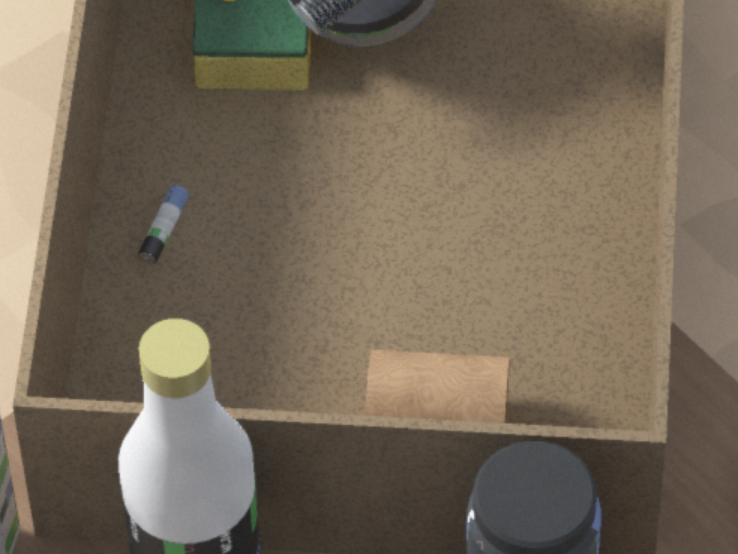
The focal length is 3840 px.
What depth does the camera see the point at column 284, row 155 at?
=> 1.99 m
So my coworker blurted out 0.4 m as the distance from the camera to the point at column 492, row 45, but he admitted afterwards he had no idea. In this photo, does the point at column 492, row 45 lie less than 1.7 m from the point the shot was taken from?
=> no
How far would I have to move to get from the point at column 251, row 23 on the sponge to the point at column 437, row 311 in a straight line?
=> 0.19 m
